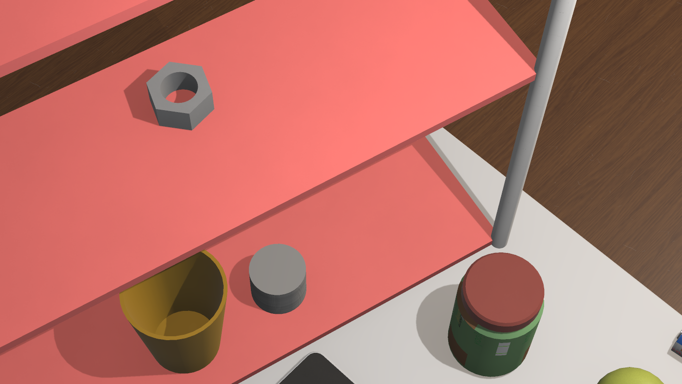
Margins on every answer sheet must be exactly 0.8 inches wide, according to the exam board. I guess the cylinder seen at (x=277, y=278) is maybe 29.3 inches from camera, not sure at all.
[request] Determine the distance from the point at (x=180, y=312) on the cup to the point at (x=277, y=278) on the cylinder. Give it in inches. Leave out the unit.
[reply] 3.5
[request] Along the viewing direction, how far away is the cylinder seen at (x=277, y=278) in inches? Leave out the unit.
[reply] 39.4
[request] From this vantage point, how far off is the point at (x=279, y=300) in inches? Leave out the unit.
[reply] 39.5
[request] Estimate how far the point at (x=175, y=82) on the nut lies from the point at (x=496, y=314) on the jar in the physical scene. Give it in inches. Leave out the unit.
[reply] 11.7
